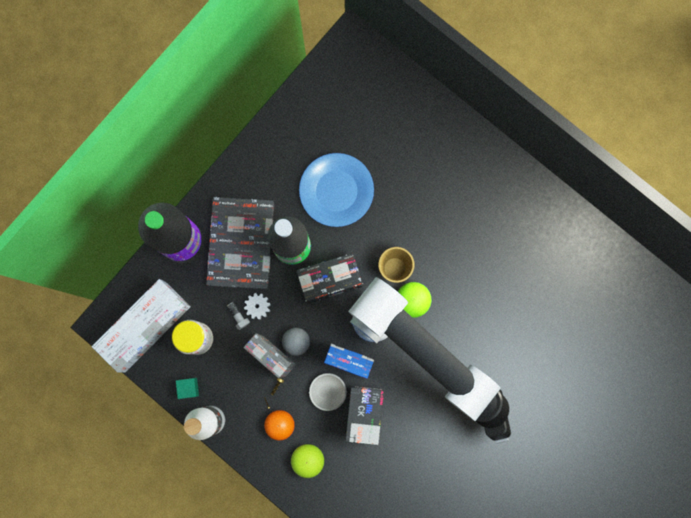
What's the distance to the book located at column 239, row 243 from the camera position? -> Approximately 6.7 ft.
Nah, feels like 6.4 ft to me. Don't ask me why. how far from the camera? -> Approximately 6.7 ft.
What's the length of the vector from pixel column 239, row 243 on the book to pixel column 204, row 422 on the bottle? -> Approximately 1.3 ft.
